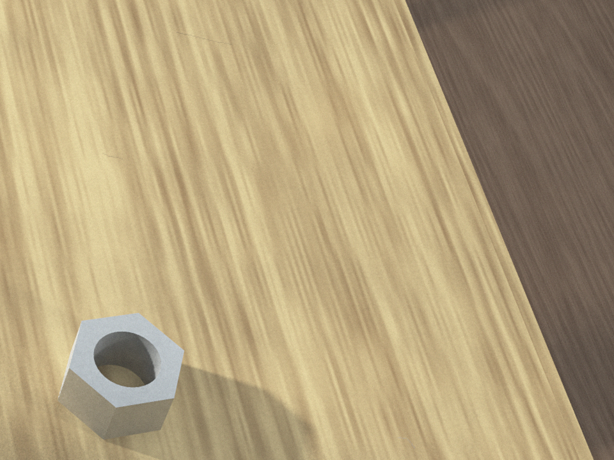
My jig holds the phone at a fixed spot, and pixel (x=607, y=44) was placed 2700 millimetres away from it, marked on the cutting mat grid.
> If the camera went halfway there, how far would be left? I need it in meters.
1.35
